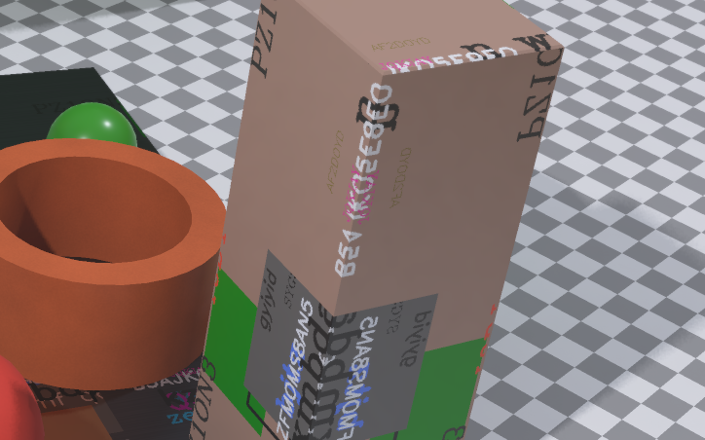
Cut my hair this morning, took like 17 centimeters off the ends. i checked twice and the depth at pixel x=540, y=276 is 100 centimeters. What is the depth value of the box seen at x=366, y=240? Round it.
72 centimeters.
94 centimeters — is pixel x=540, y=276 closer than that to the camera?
No.
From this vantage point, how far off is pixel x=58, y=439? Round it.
82 centimeters.
